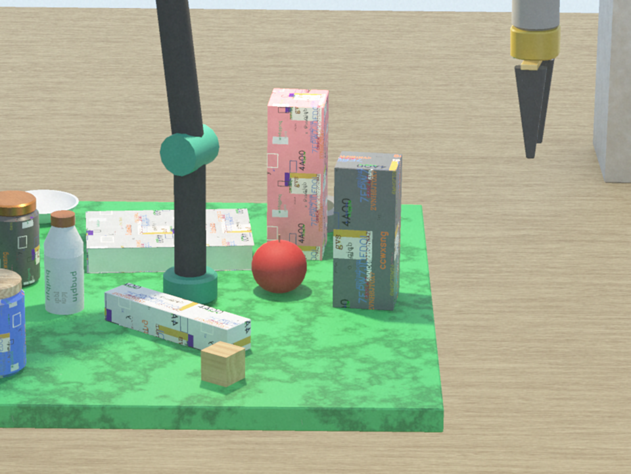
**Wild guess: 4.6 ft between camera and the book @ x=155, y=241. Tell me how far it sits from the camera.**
approximately 12 ft

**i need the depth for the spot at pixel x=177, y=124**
approximately 11.3 ft

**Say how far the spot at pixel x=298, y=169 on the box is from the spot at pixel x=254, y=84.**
approximately 12.1 ft

